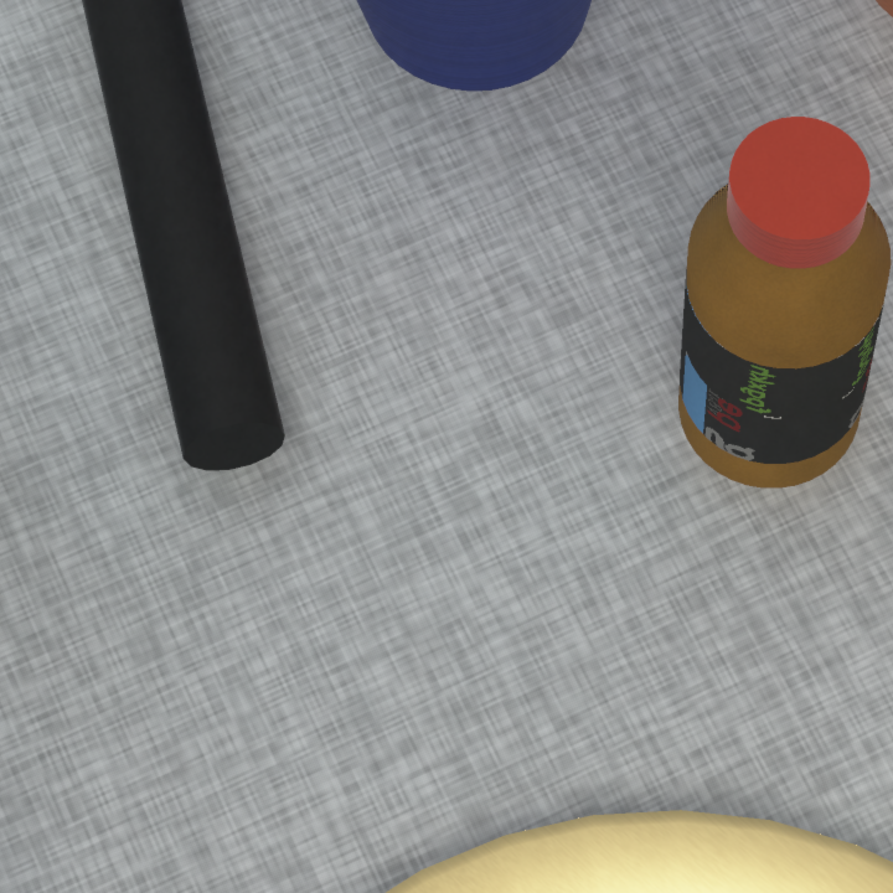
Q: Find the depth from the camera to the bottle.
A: 60.1 centimeters
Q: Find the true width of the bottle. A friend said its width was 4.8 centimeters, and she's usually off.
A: 4.4 centimeters
